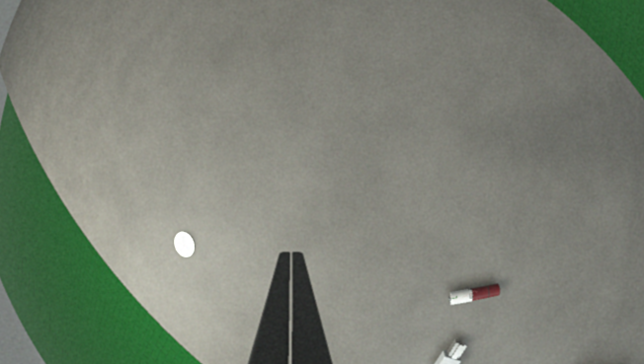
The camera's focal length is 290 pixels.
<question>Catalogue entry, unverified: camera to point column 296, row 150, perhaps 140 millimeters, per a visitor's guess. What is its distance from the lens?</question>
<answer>233 millimeters</answer>
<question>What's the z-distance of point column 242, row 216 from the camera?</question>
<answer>246 millimeters</answer>
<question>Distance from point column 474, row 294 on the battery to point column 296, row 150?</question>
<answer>189 millimeters</answer>
